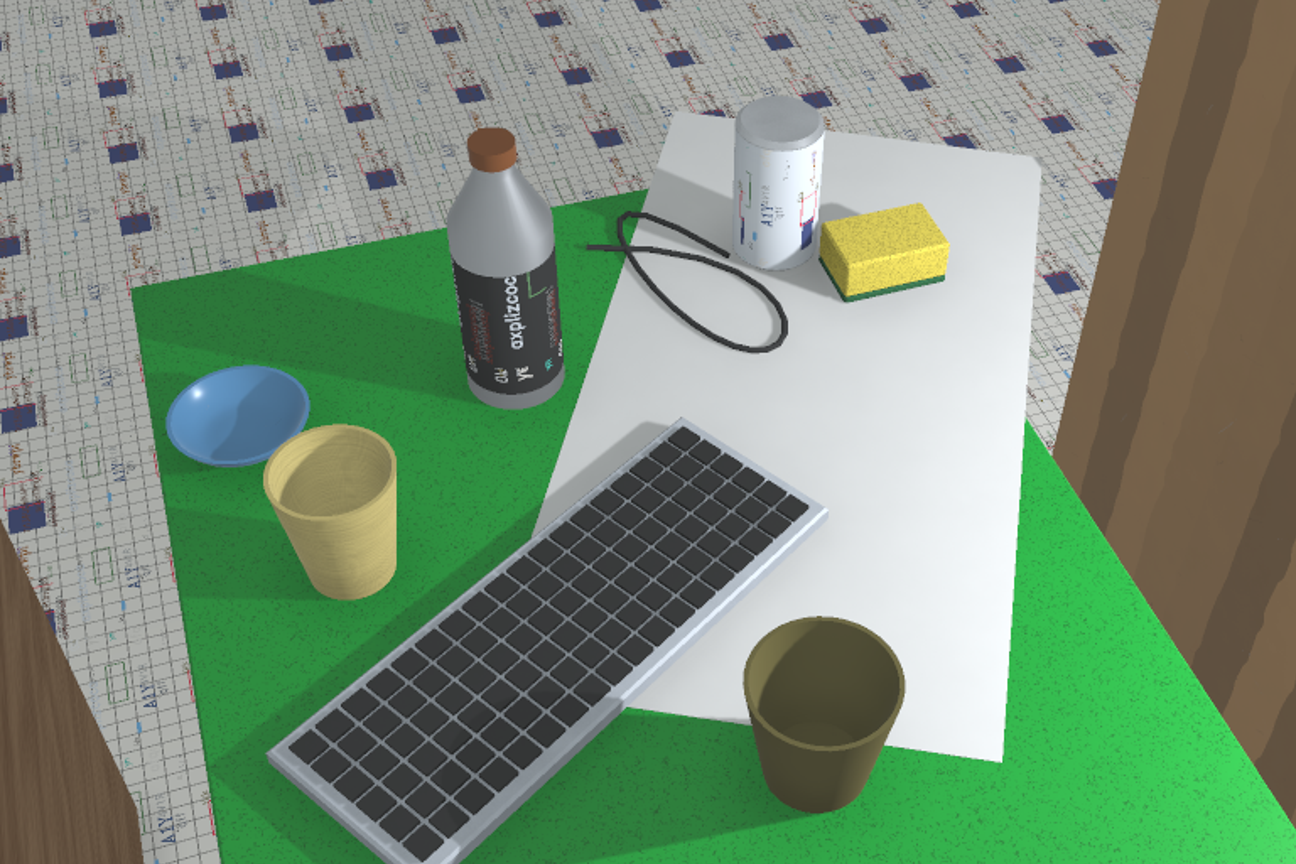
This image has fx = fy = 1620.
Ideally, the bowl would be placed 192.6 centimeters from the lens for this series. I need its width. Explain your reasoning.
Distance ≈ 110.4 cm
Edges: (167, 416), (307, 416)
Span in pixels = 307 − 167 = 140 px
Real span = distance × span in pixels ÷ focal length = 110.4 × 140 ÷ 1620 = 9.5 cm
